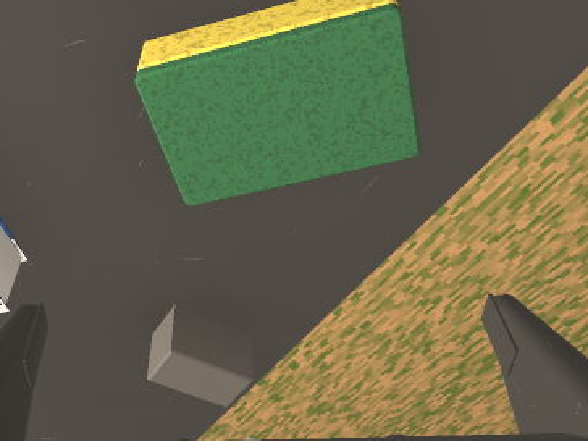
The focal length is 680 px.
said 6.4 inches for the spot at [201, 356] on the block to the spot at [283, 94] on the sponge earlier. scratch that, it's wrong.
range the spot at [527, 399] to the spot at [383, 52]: 4.6 inches
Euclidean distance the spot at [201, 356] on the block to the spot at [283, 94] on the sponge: 5.5 inches
